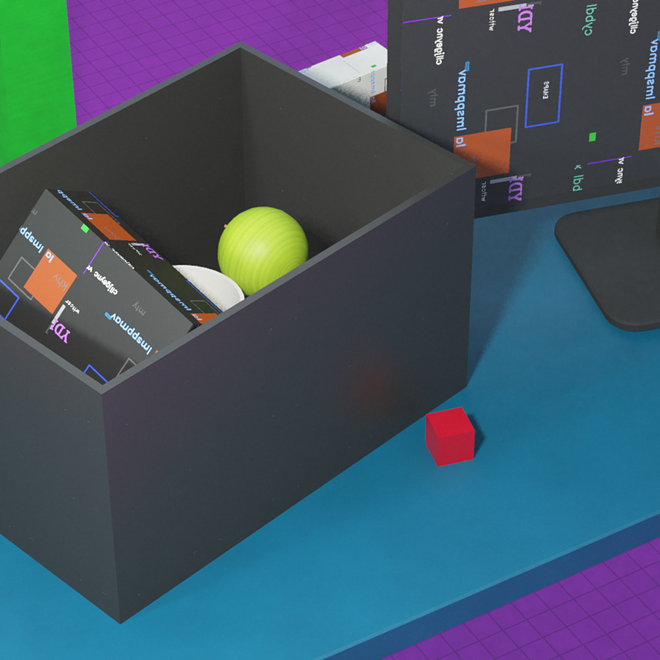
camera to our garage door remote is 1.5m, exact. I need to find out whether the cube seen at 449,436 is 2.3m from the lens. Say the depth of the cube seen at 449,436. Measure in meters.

1.85

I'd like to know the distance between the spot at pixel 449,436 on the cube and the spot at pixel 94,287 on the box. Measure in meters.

0.33

